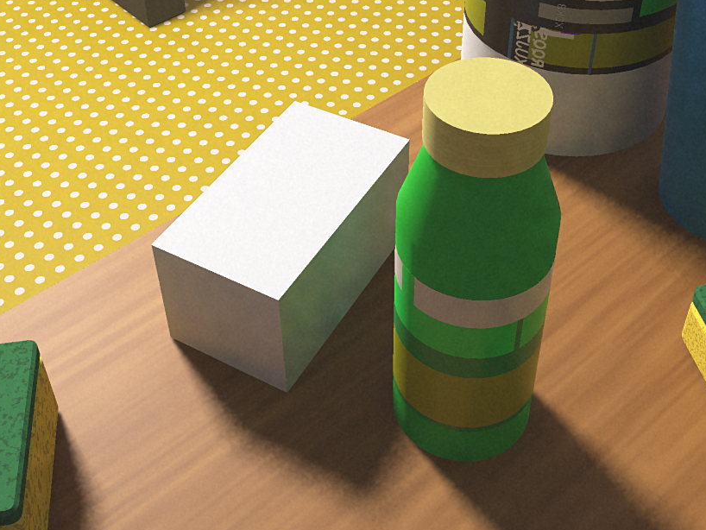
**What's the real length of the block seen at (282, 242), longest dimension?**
around 94 millimetres

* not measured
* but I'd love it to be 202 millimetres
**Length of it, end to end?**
around 94 millimetres

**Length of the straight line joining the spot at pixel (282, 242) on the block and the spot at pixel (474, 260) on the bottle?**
around 81 millimetres

